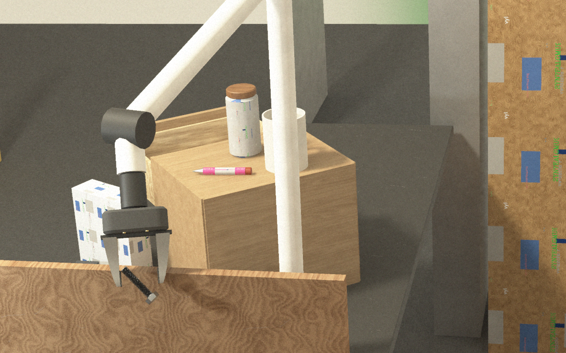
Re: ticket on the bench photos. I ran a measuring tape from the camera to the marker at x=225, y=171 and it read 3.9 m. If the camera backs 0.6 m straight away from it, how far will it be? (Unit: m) 4.5 m
